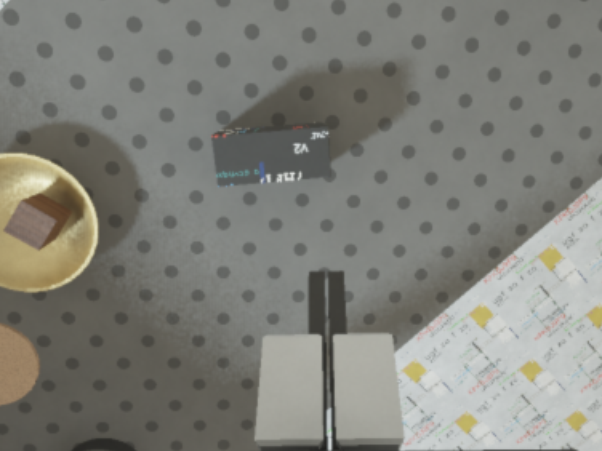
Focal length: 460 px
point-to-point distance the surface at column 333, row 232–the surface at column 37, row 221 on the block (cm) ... 27.3
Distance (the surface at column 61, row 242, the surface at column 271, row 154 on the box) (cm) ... 23.1
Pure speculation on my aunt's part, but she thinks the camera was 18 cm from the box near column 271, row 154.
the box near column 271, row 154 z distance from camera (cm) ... 38.9
